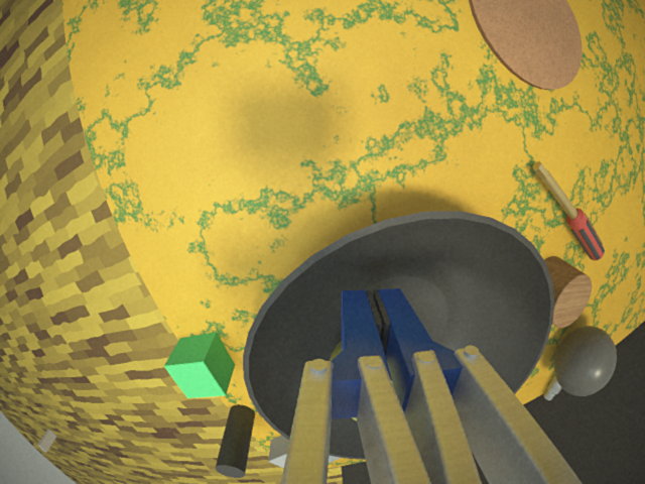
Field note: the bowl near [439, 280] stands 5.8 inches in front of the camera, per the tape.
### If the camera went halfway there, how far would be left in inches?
Going by the figure you gave, it's 2.9 inches.

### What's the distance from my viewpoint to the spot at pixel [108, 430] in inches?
The camera is 41.8 inches from the spot at pixel [108, 430].

